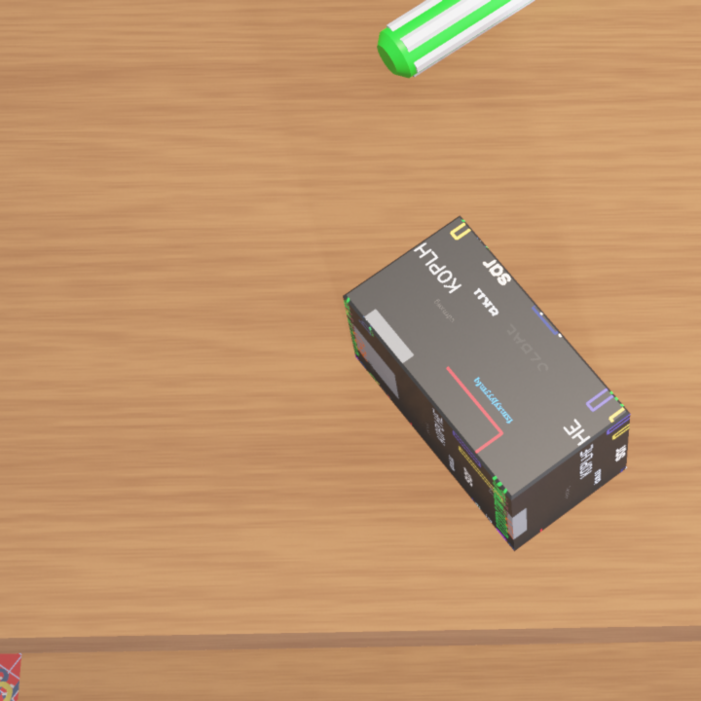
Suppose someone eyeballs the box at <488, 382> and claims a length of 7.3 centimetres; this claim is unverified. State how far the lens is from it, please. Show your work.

True size ≈ 8.5 cm
Opposite edges: (392, 262), (584, 497)
Apparent size = sqrt((584 - 392)^2 + (497 - 262)^2) = 303 px
Focal length ≈ 2240 px
Depth = focal length * true size / apparent size = 2240 * 8.5 / 303 = 62.8 cm
